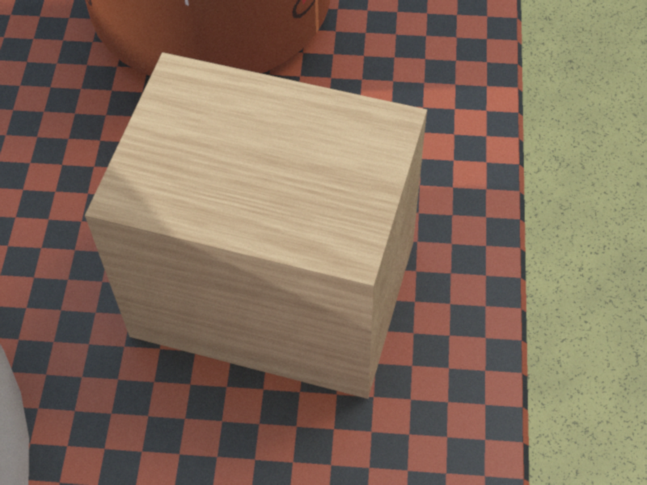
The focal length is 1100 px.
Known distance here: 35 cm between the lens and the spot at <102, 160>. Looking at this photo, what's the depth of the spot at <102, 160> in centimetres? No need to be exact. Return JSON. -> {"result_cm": 35}
